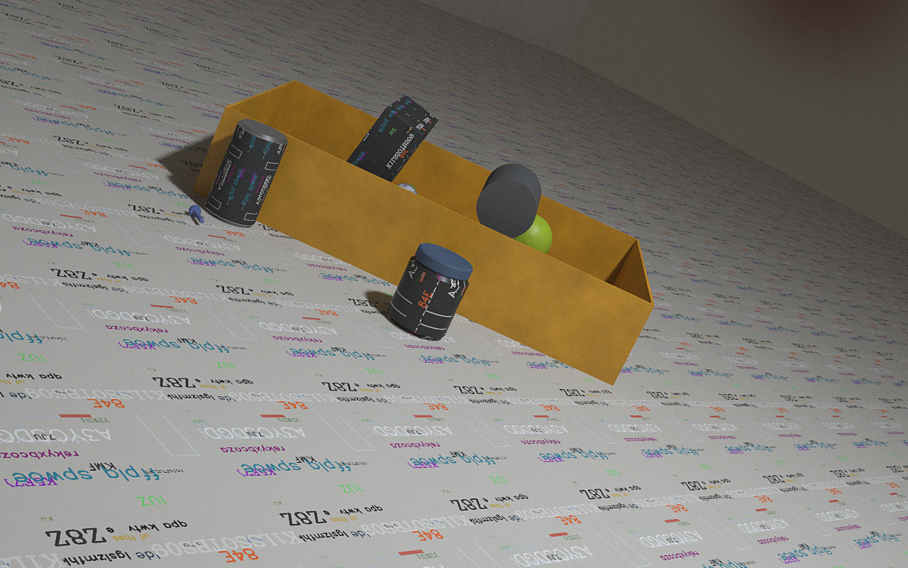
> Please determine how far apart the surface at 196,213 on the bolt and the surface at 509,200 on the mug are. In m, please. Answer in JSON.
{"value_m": 0.4}
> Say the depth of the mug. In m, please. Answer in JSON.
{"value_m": 1.6}
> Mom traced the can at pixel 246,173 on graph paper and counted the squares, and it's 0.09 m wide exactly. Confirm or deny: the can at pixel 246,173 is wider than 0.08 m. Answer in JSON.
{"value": true}
